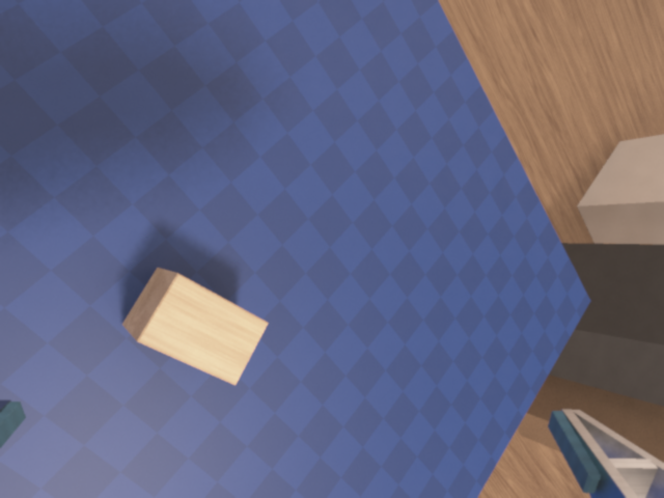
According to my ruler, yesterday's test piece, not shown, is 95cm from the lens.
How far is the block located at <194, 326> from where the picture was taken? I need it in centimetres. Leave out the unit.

17.9

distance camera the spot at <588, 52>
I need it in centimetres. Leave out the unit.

179.2

